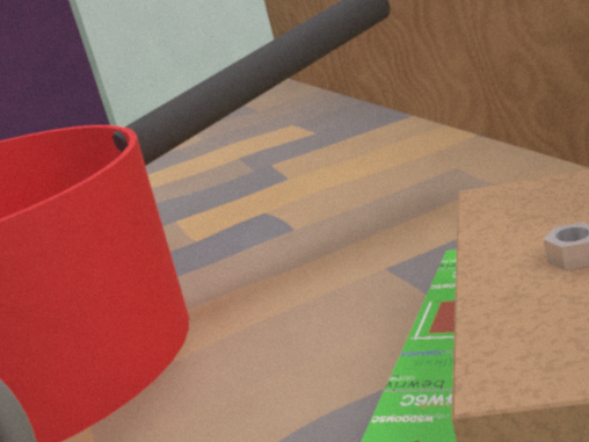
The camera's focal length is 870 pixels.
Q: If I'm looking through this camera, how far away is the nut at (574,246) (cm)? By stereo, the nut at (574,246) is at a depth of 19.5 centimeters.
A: 19.5 centimeters.
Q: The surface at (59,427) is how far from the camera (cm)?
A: Approx. 26.5 centimeters.
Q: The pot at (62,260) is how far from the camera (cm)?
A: Approx. 25.6 centimeters.
